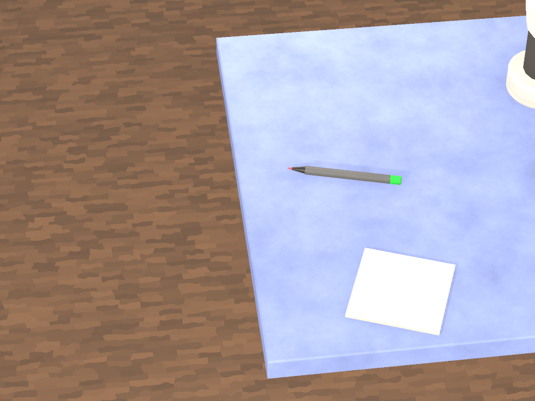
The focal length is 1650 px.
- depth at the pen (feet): 6.7
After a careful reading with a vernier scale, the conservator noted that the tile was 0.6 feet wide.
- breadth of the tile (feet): 0.6
